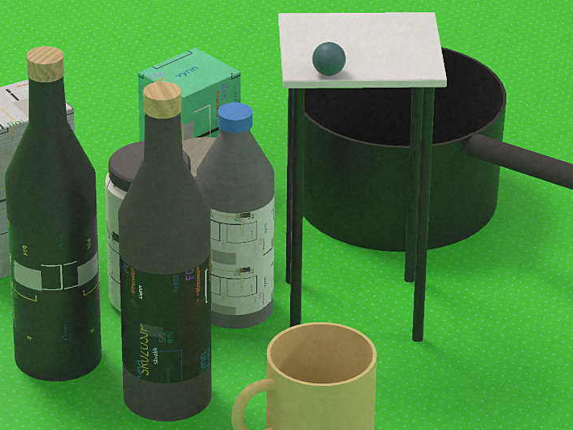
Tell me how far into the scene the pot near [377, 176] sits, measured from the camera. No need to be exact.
Estimated at 2.5 metres.
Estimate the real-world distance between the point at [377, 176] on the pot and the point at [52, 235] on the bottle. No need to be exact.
roughly 0.4 metres
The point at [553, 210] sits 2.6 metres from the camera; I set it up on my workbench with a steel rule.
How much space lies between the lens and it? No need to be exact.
2.6 metres, going by the figure you gave.
